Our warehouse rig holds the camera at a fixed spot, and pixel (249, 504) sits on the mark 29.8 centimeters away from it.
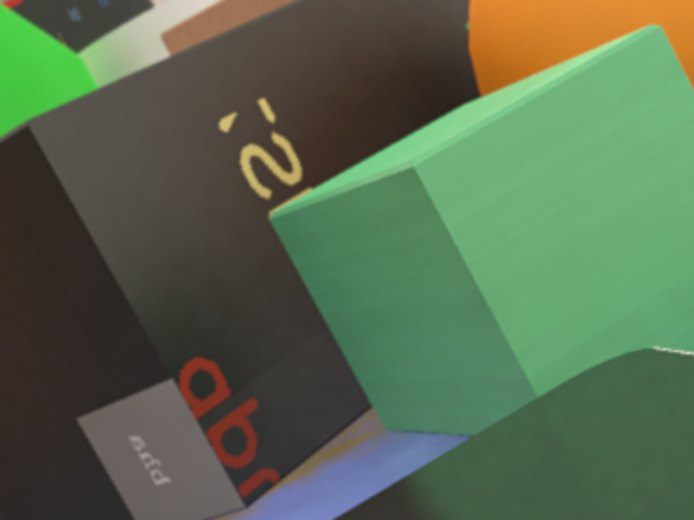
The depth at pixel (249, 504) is 29.8 centimeters.
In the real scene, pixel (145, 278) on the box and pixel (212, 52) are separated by 5.3 centimeters, point to point.
